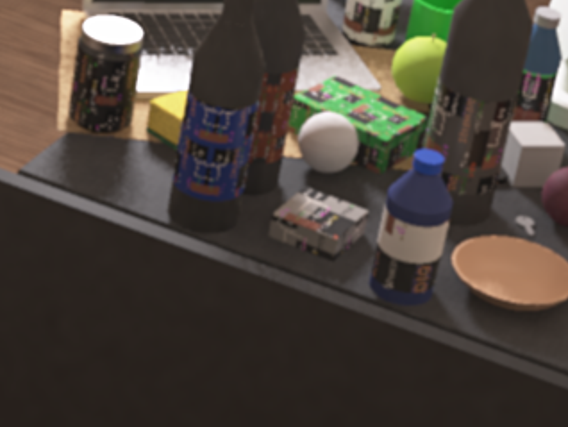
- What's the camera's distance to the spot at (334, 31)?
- about 3.09 m
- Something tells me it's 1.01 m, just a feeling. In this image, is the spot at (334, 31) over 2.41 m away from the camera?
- yes
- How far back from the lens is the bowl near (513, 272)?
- about 2.65 m
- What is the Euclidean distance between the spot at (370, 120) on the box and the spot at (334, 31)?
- about 0.3 m
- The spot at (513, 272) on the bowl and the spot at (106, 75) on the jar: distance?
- about 0.5 m
